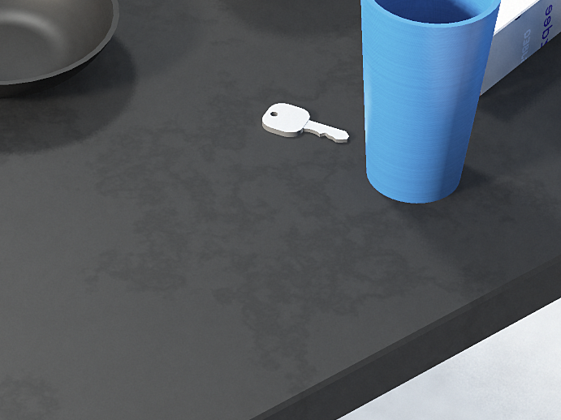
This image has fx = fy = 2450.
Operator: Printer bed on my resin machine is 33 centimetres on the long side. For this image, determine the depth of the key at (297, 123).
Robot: approx. 123.9 centimetres
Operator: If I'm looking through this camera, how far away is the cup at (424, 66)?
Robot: approx. 113.6 centimetres
